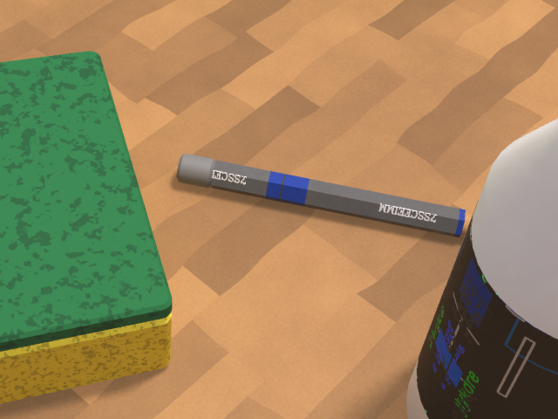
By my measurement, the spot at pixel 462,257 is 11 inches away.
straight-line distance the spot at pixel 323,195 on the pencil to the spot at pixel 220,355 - 3.1 inches
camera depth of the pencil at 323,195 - 15.2 inches
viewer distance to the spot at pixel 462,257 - 11 inches
